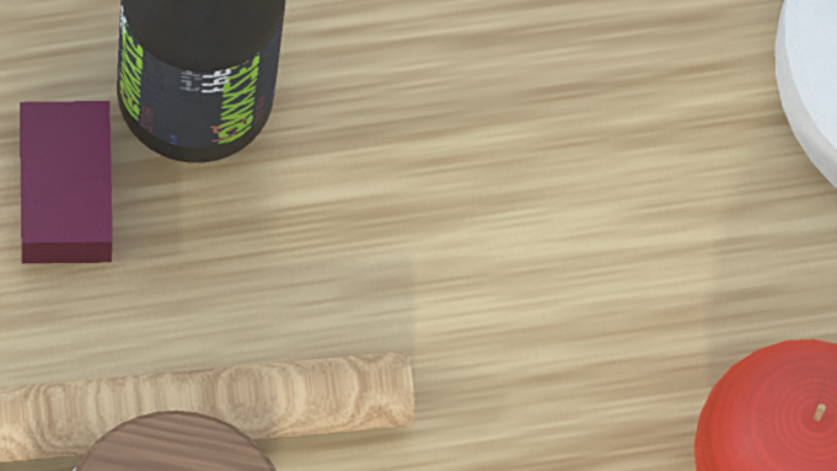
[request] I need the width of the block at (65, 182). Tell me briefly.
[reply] I'd put it at 0.03m.
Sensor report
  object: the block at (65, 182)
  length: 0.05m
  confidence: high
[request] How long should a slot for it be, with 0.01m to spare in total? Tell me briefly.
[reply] That would be 0.06m.
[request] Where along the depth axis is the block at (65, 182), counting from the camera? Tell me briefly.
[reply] The camera is 1.83m from the block at (65, 182).
